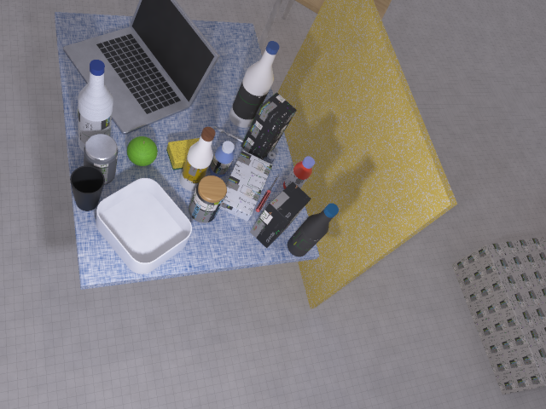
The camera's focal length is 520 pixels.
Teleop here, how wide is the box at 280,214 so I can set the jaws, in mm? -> roughly 68 mm
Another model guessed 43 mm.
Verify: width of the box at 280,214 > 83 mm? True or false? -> false
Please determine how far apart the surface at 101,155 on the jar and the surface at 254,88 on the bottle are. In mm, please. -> roughly 430 mm
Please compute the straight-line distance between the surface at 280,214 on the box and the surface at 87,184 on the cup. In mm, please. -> roughly 467 mm
